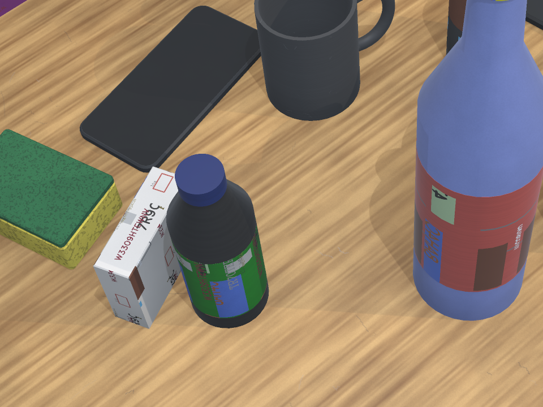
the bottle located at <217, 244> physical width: 5 cm.
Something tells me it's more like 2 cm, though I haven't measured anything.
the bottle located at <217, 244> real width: 5 cm.
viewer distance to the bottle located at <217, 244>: 68 cm.
